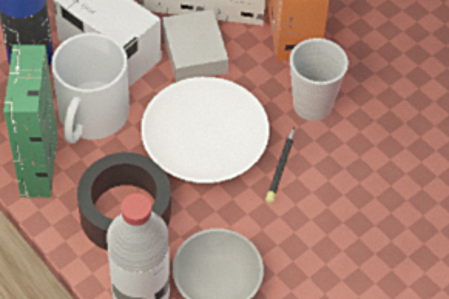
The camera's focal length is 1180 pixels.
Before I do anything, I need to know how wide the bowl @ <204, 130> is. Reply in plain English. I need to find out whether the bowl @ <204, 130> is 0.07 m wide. The width of the bowl @ <204, 130> is 0.15 m.
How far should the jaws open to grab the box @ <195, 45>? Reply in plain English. The width of the box @ <195, 45> is 0.07 m.
